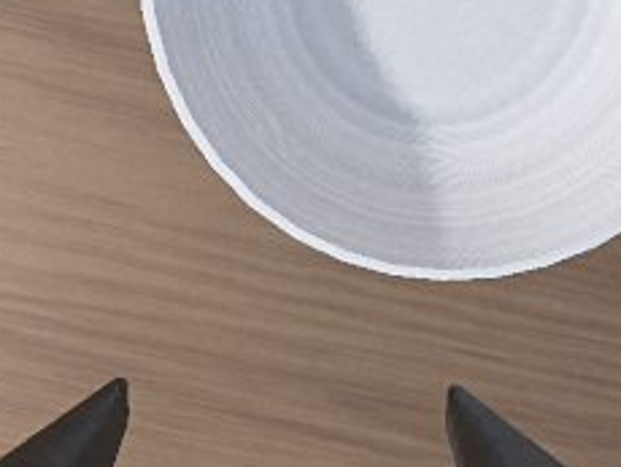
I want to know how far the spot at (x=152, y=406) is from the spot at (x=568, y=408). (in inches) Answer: 5.9 inches.
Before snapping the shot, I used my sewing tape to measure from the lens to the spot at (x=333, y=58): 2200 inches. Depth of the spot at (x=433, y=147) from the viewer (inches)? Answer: 9.2 inches.
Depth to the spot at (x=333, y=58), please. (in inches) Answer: About 8.9 inches, going by the photo. Is 2200 inches a typo?
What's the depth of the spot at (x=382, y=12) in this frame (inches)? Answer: 8.8 inches.
